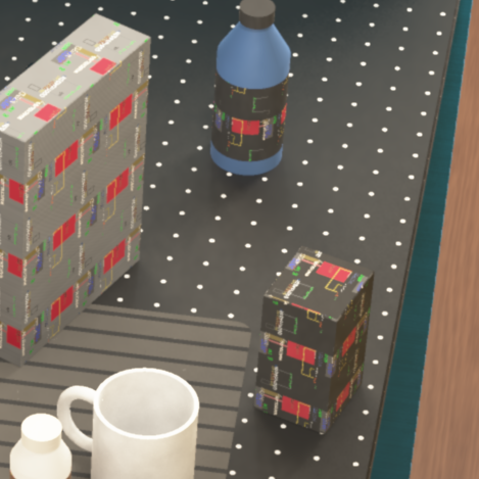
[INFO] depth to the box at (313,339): 2.53 meters.
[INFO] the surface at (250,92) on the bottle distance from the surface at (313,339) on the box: 0.32 meters.
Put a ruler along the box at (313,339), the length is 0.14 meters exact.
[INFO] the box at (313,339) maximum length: 0.14 meters.
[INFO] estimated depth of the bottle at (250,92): 2.81 meters.
